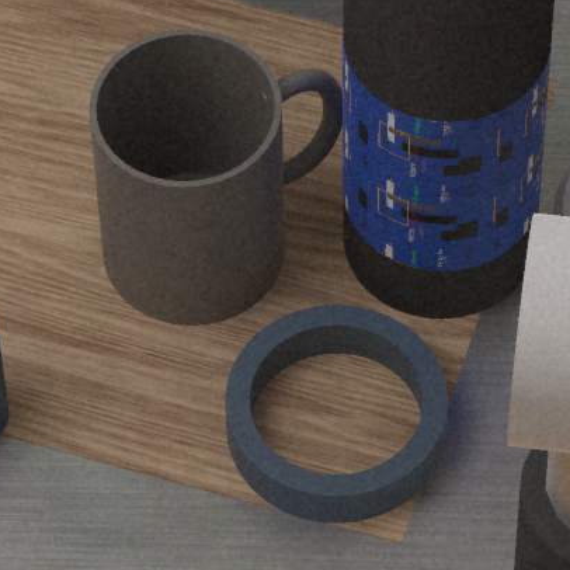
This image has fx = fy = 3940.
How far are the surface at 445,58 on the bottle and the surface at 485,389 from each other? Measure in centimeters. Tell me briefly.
About 21 cm.
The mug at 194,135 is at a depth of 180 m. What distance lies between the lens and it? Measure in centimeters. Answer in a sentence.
It looks closer to 178 cm, so I'd double-check that 180 m.
